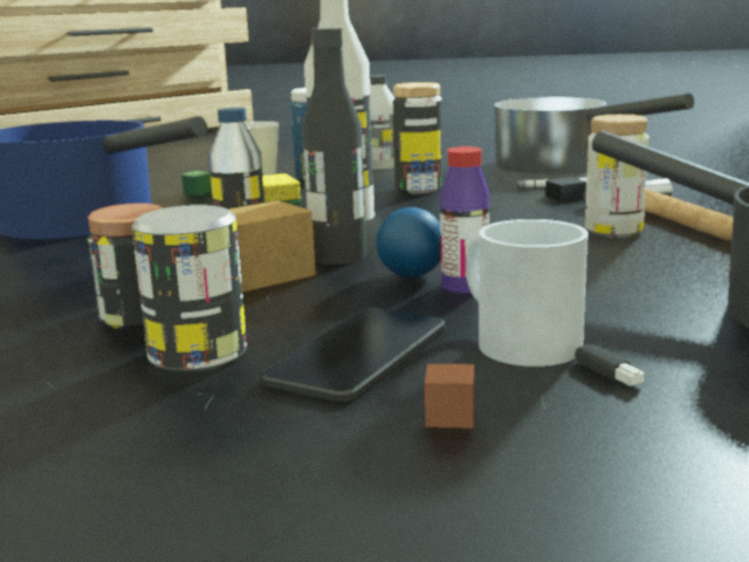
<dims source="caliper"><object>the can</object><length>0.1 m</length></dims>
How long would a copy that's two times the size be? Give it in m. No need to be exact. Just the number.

0.2

